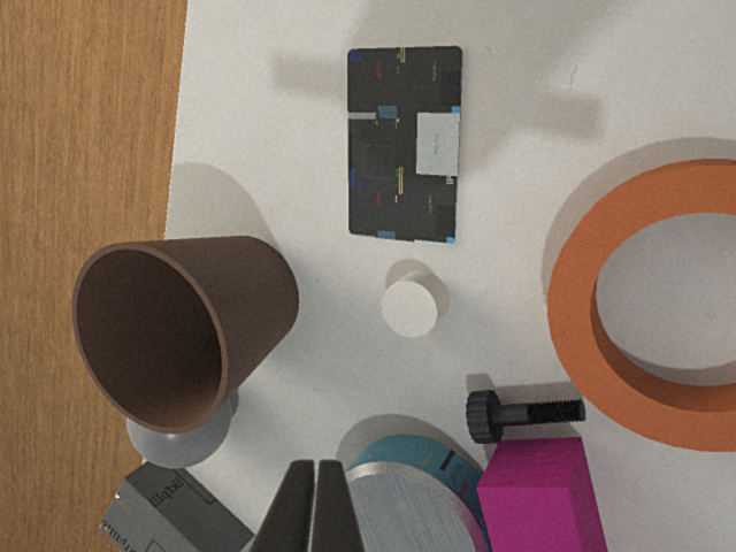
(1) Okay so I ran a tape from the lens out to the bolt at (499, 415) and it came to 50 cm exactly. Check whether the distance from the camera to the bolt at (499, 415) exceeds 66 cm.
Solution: no
